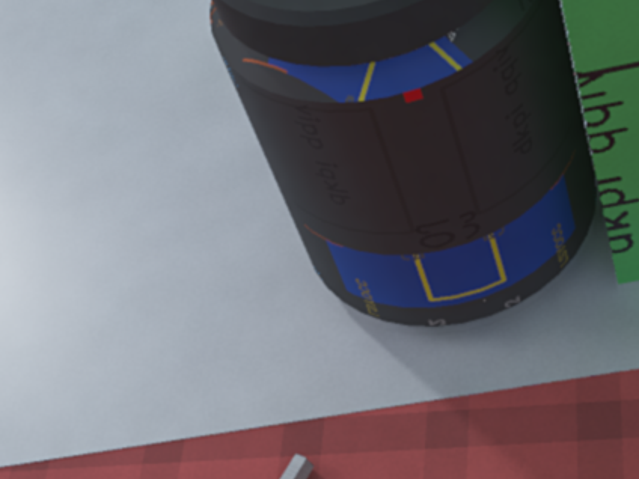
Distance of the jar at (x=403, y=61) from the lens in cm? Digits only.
29.1
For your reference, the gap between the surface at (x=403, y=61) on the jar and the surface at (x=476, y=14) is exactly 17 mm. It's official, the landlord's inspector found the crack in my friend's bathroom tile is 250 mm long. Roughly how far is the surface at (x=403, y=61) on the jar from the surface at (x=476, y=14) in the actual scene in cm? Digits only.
1.7
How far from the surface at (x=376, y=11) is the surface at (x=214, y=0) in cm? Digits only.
3.9
